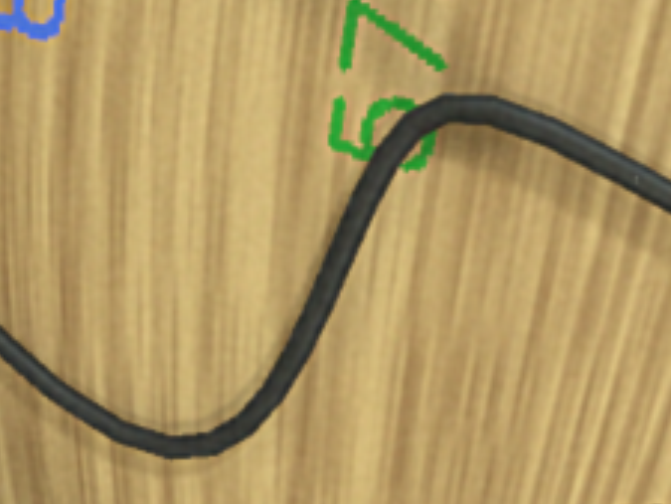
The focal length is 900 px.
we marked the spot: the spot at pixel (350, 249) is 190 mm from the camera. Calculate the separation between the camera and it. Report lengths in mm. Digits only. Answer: 190
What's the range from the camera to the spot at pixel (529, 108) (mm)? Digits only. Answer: 173
